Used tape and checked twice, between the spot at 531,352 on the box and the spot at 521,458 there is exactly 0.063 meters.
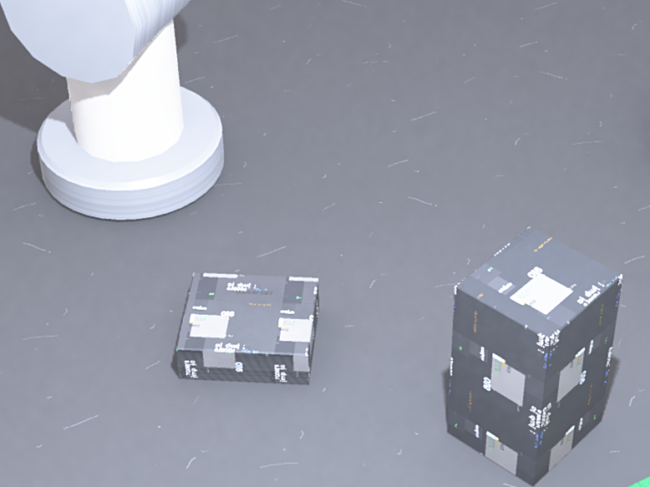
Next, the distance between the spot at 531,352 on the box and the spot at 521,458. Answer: 0.063 meters.
